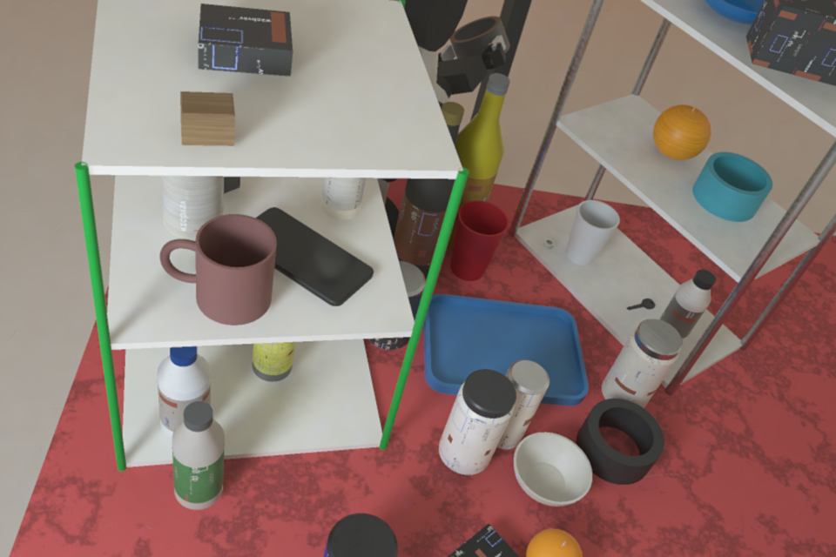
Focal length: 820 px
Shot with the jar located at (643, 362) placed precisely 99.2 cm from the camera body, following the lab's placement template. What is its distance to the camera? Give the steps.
Distance ≈ 99.2 cm (as stated)
No estimate is needed, so the answer is 99.2 cm.
